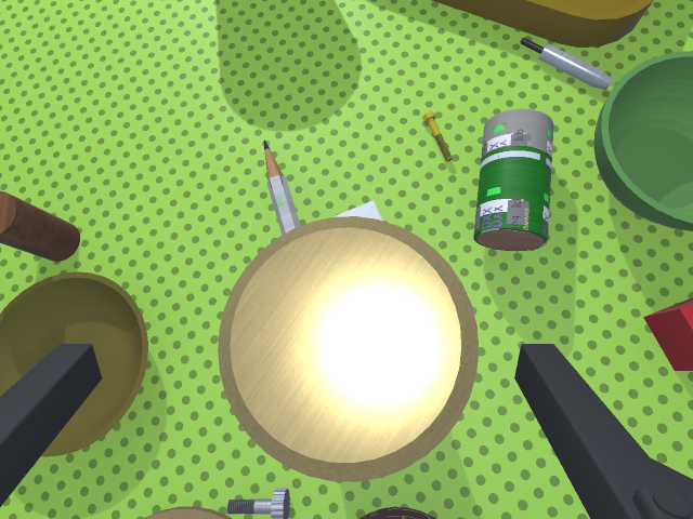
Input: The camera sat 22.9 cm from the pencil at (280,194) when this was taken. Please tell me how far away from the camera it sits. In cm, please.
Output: 22.9
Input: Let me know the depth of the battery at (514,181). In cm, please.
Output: 19.6
